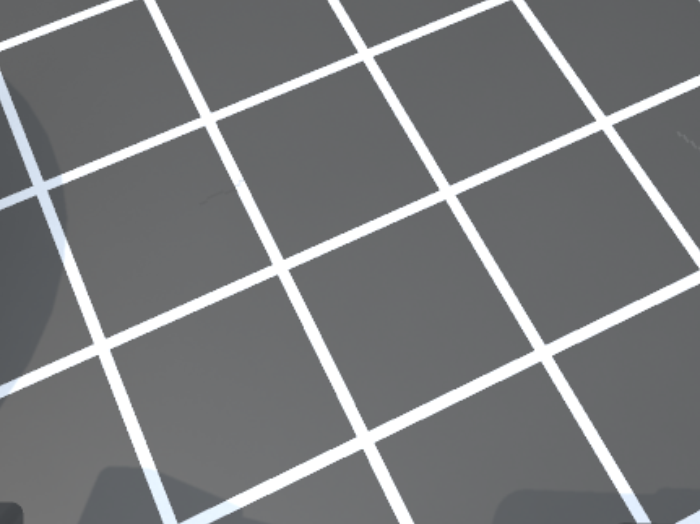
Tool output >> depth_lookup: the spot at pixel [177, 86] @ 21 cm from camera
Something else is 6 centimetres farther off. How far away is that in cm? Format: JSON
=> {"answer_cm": 27}
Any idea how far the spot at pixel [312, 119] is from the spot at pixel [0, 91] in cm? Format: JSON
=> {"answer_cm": 8.9}
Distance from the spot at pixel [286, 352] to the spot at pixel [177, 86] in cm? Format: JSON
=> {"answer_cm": 8.4}
